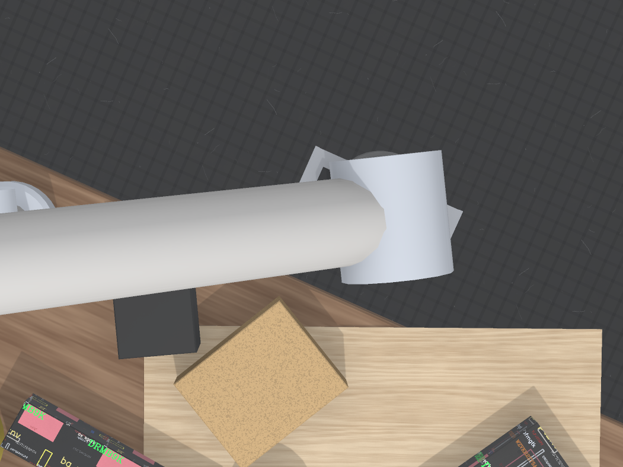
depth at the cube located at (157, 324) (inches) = 44
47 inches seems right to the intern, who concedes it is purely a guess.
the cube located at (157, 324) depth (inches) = 44
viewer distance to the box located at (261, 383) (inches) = 44.9
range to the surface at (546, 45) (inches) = 80.2
